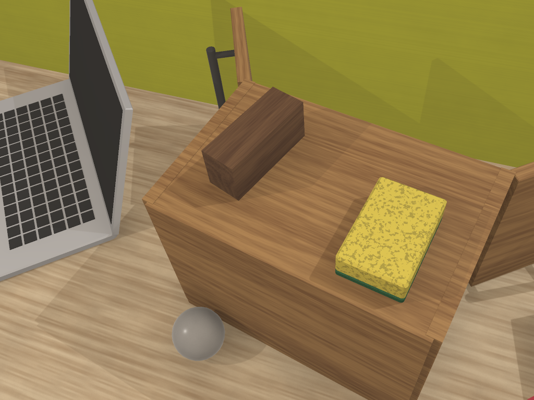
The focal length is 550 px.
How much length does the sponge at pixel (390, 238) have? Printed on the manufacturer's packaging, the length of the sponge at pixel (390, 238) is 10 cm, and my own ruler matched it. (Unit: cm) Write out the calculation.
Actual size = 10.0 cm, as given
There's nothing to calculate: the length is 10.0 cm.
